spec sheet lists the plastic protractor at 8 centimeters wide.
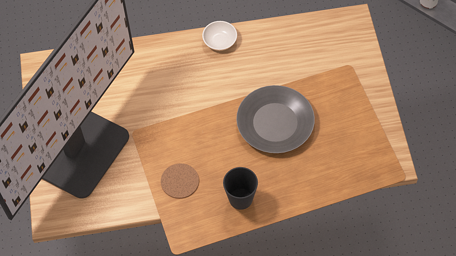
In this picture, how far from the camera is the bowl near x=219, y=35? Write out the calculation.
True size ~ 9.2 cm
Edges: (202, 35), (236, 35)
Size in the image = 236 - 202 = 34 px
Focal length ~ 950 px
Depth = focal length * true size / size in the image = 950 * 9.2 / 34 = 257.1 cm
